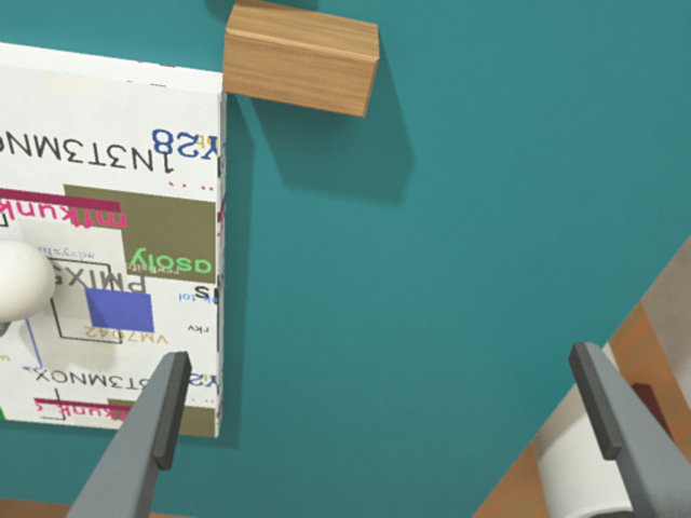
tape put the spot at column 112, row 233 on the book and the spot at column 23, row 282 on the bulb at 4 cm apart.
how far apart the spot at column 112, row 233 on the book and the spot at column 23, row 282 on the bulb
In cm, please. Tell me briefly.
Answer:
Based on your figure, 4 cm.
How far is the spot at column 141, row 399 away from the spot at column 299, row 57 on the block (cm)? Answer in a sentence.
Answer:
I get 13 cm.
